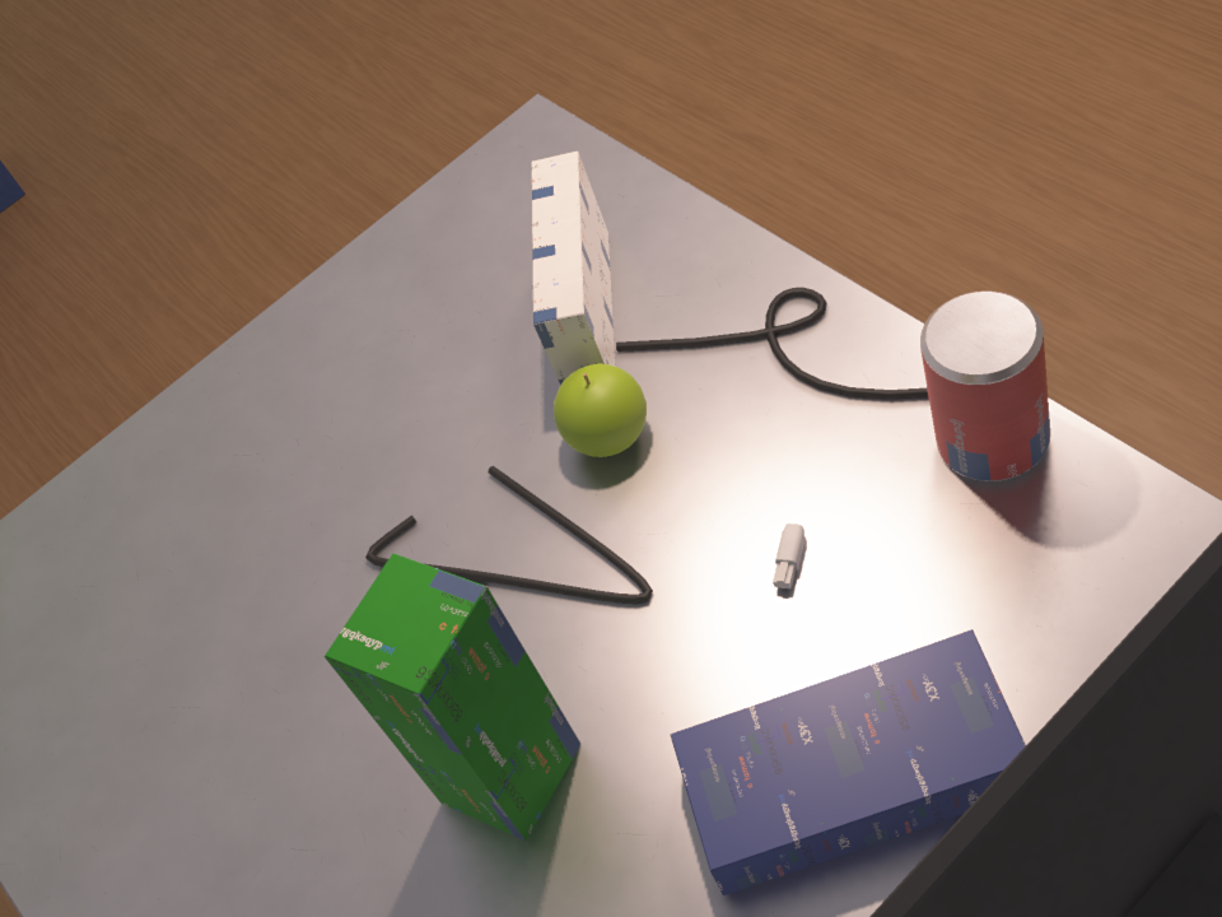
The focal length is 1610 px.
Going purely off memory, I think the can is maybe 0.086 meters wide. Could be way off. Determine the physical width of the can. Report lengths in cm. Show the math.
Distance from the camera: about 99.7 cm
Edge pixels: (929, 390), (1047, 381)
Size in the image = sqrt((1047 - 929)^2 + (390 - 381)^2) = 118 px
Actual size = distance from the camera * size in the image / focal length = 99.7 * 118 / 1610 = 7.3 cm
